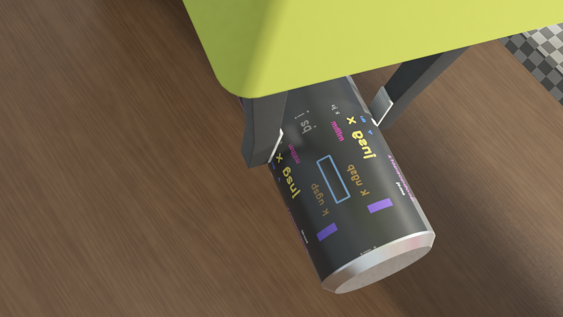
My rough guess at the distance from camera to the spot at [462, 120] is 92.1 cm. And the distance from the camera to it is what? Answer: Somewhere near 148.6 cm.
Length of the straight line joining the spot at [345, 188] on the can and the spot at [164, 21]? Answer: It comes to 125.1 cm.
